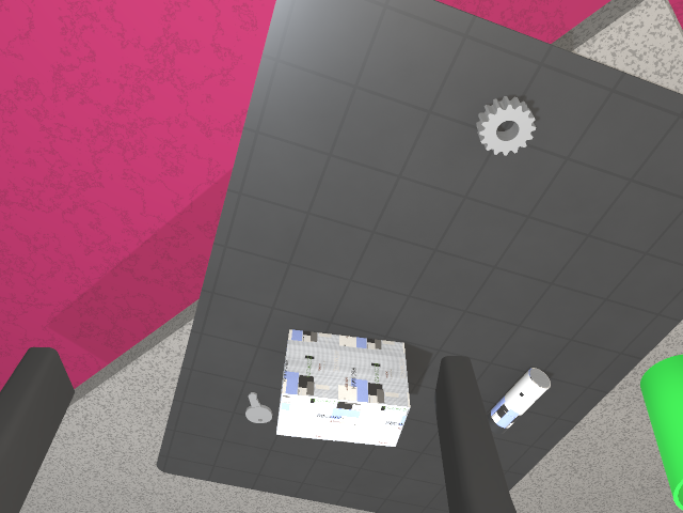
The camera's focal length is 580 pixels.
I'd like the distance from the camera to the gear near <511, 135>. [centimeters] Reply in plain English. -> That's 34.7 cm.
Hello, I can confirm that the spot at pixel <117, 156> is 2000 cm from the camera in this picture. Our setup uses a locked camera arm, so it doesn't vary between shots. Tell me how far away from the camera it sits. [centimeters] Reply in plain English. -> I think there's been a mix-up: it looks like 134.9 cm, not 2000 cm.
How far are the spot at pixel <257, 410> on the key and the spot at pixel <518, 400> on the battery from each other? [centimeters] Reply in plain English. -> About 23 cm.
